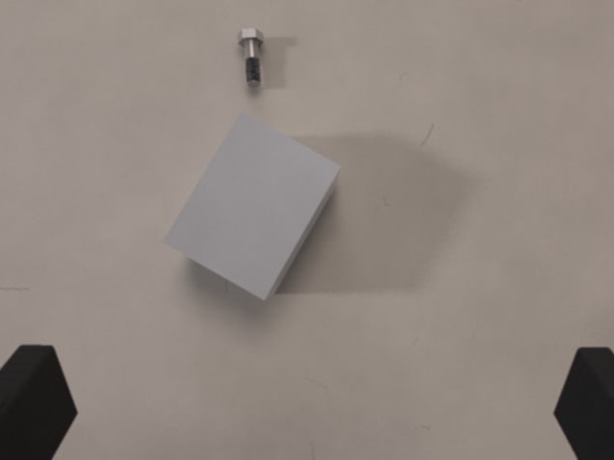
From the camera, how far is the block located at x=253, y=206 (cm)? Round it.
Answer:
Roughly 16 centimetres.
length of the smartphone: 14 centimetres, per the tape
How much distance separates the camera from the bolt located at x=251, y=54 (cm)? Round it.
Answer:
Roughly 19 centimetres.
